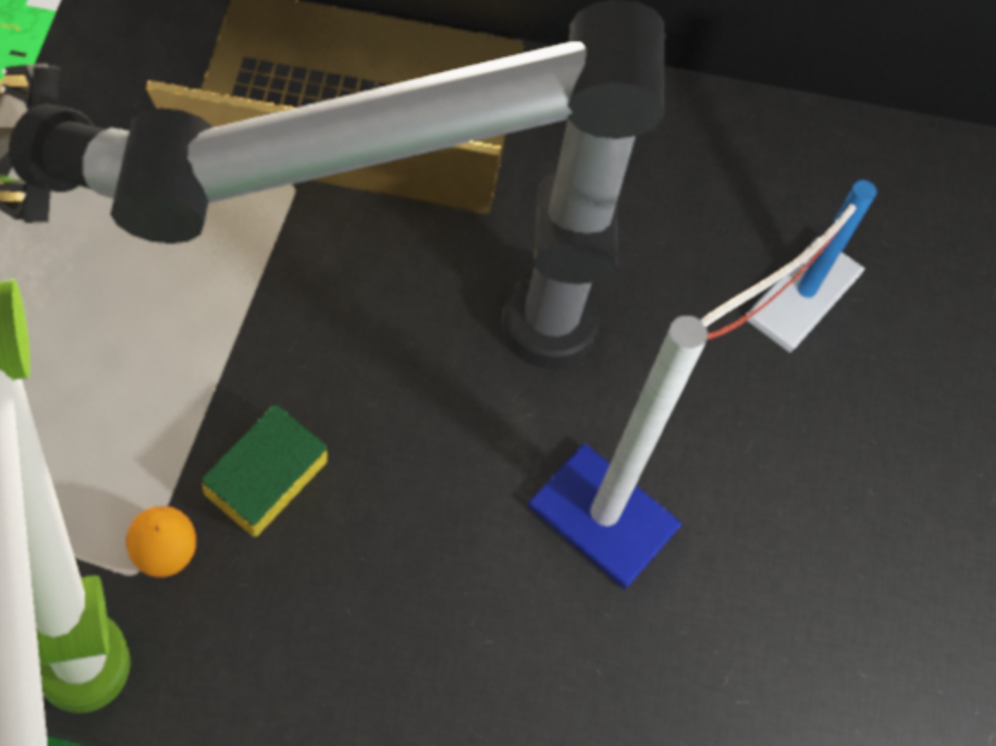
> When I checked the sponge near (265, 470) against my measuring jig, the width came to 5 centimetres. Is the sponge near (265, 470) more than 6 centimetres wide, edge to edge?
No.
